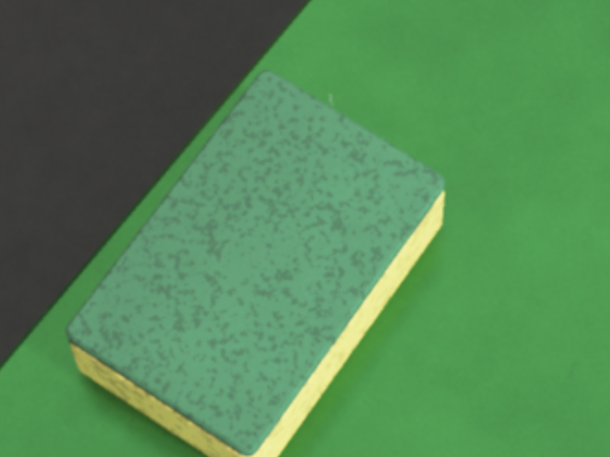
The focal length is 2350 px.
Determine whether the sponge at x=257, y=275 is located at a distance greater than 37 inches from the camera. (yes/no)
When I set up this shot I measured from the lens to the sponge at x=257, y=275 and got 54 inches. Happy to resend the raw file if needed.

Yes

